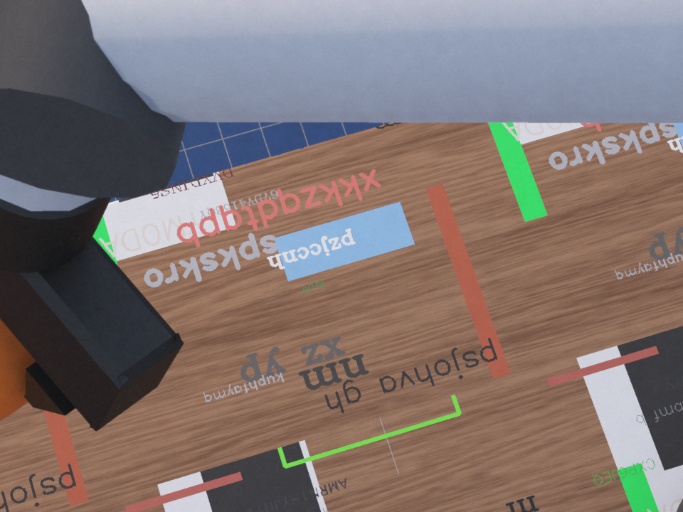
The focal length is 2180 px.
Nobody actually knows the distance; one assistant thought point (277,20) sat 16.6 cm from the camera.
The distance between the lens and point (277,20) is 59.7 cm.
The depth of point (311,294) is 102.7 cm.
